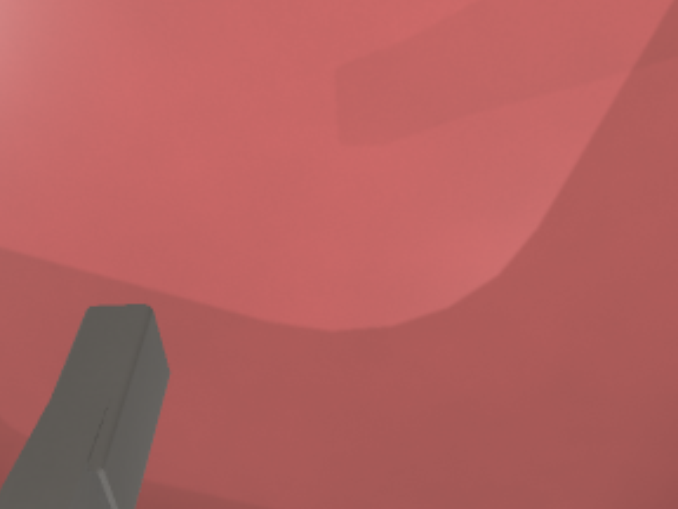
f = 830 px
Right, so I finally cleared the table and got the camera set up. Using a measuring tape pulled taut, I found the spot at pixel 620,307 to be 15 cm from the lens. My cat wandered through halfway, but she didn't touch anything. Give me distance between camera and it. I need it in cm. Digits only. 15
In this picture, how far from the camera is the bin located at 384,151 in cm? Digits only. 13.2
